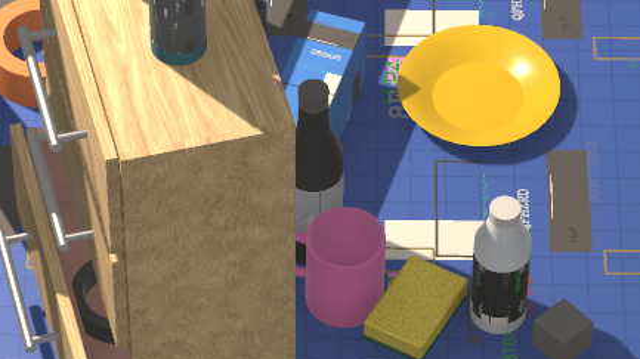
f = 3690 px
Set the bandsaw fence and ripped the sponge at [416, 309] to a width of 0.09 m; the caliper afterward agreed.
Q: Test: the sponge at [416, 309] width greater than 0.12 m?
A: no
